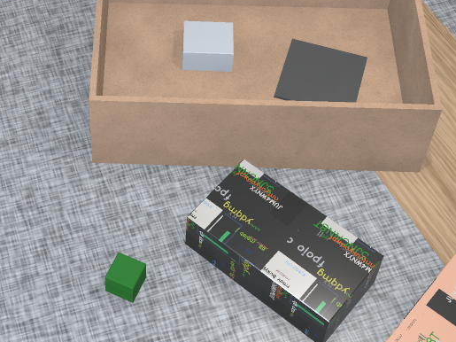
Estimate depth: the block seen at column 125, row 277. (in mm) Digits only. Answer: 1113
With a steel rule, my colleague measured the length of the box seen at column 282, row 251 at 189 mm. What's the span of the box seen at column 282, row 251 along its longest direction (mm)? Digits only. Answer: 189
